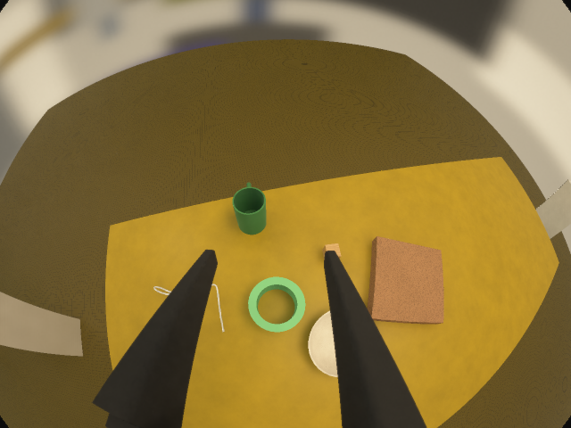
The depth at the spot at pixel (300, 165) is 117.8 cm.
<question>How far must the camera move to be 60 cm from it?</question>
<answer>57.8 cm</answer>
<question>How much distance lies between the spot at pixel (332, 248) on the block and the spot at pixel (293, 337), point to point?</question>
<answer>16.1 cm</answer>
